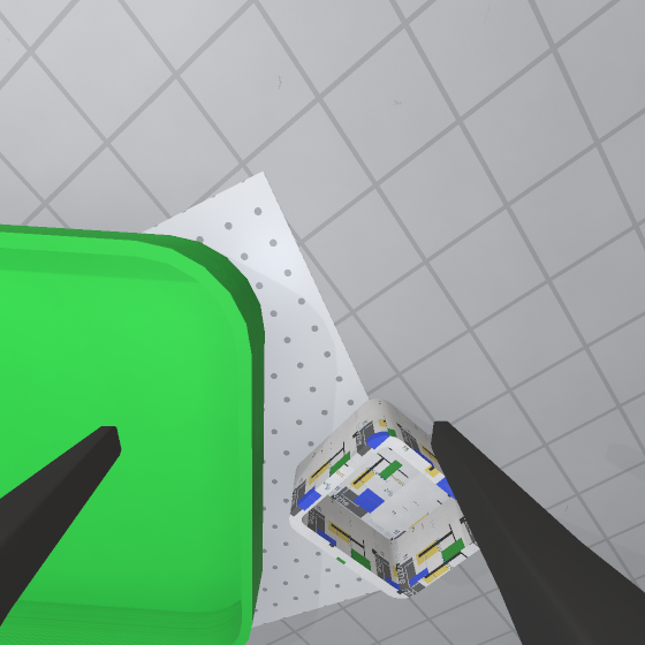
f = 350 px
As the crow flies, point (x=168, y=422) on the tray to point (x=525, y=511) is 203 mm.
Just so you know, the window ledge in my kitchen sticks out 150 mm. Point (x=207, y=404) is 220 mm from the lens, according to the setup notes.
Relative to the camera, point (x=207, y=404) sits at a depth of 220 mm.
